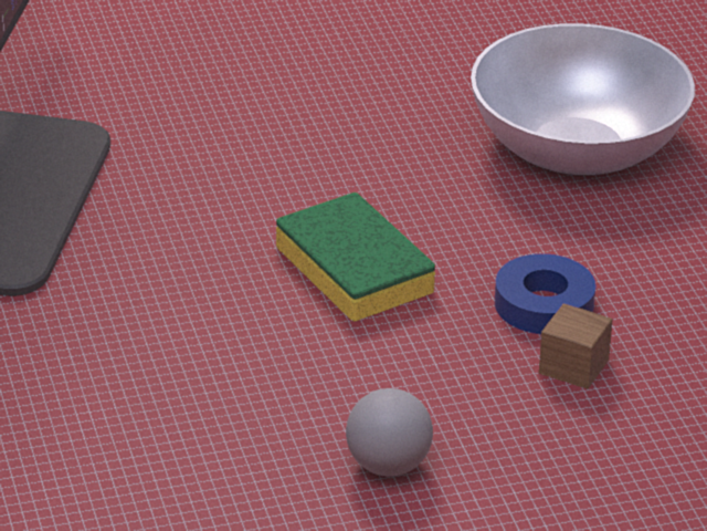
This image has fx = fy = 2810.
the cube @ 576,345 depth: 6.2 ft.
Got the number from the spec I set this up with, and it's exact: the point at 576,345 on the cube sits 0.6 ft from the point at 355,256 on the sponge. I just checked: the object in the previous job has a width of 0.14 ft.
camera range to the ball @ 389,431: 5.8 ft.
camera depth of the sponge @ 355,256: 6.4 ft.
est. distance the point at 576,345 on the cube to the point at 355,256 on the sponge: 0.6 ft.
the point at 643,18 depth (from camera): 7.5 ft.
